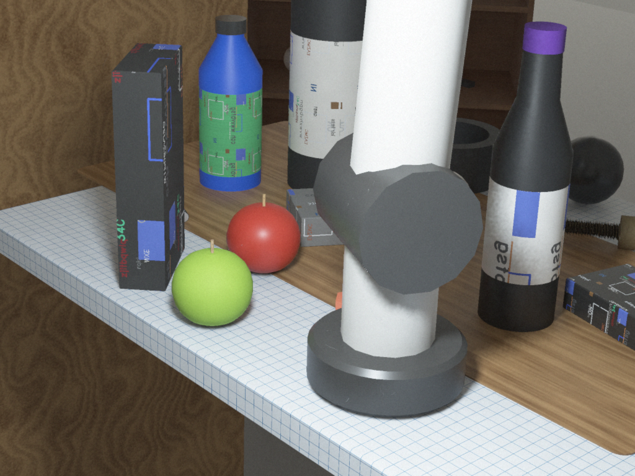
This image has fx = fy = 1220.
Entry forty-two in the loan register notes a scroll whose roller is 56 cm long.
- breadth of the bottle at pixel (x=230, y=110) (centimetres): 6
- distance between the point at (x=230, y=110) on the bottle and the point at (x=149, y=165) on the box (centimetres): 23
